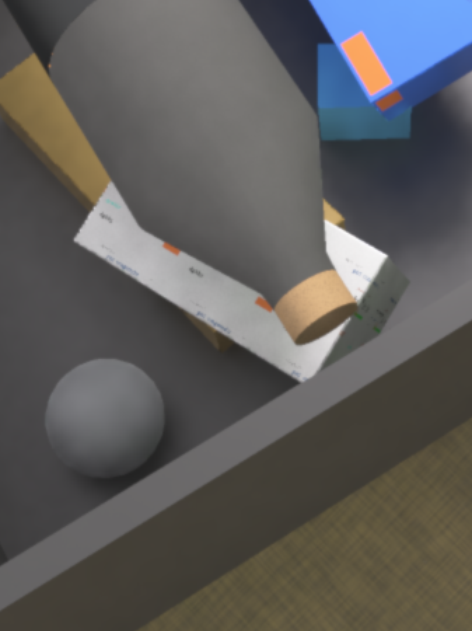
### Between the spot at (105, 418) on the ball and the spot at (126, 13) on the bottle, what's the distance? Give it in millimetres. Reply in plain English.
About 194 mm apart.

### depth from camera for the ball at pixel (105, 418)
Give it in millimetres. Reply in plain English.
Roughly 623 mm.

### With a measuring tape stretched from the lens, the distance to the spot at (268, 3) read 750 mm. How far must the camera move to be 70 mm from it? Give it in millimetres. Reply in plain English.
That would be 680 mm.

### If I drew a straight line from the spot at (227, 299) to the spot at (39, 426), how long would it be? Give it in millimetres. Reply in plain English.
I get 146 mm.

